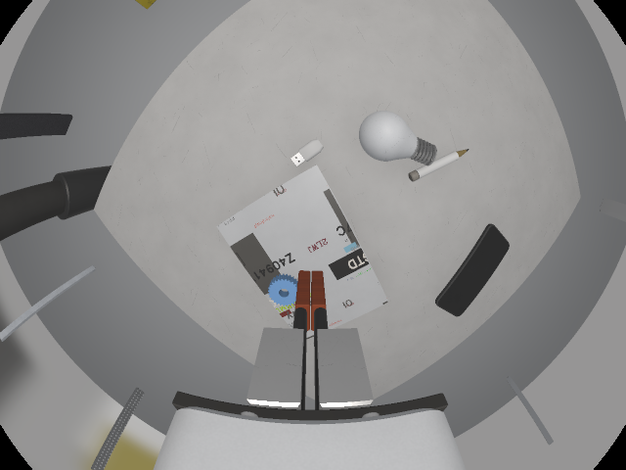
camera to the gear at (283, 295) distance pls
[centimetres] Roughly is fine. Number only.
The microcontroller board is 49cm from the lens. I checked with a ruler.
27

